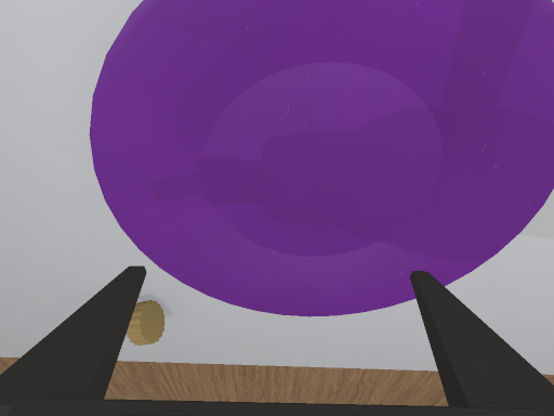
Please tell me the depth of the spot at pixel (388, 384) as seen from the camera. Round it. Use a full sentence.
The distance from the camera to the spot at pixel (388, 384) is 93 in.
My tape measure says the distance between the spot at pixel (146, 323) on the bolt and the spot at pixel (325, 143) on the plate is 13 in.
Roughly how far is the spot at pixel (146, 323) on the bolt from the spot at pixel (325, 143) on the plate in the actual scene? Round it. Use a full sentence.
In the real scene, the spot at pixel (146, 323) on the bolt and the spot at pixel (325, 143) on the plate are separated by 13 in, point to point.
